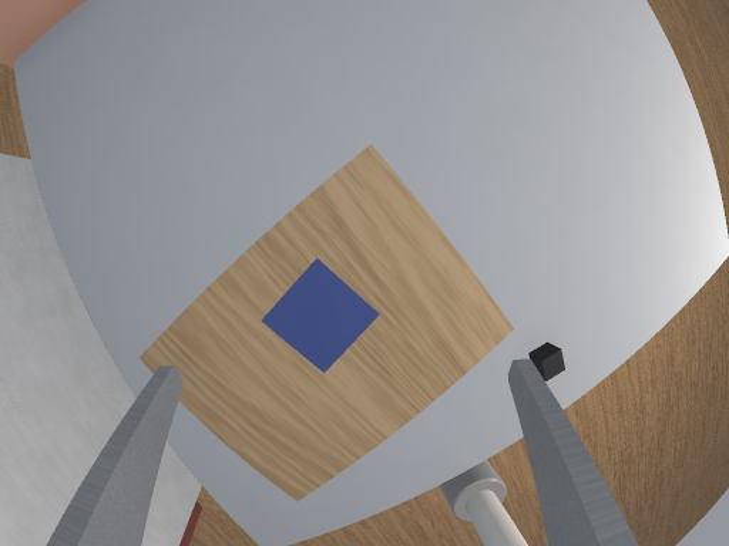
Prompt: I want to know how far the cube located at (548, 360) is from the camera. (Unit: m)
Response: about 0.411 m

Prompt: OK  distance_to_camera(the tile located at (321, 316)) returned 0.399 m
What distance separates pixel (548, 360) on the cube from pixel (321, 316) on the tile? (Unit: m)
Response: about 0.291 m

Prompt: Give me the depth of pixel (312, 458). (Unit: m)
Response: about 0.424 m

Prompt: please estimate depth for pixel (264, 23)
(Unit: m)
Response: about 0.349 m

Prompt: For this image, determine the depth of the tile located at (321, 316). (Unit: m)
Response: 0.399 m

